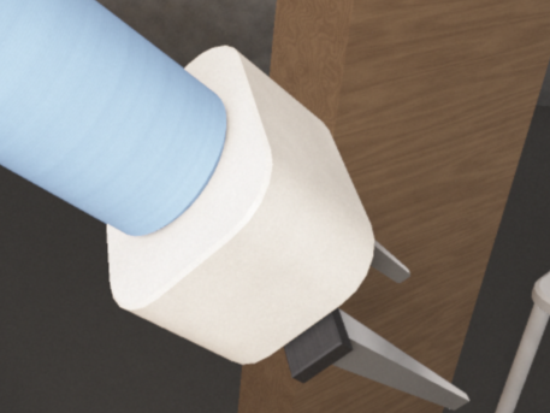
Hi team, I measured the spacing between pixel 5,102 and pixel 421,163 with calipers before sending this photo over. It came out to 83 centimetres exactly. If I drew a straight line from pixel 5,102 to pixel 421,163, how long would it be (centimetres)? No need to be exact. 83 centimetres
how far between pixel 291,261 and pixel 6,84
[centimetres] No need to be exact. about 7 centimetres
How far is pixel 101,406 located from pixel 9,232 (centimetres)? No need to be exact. about 59 centimetres
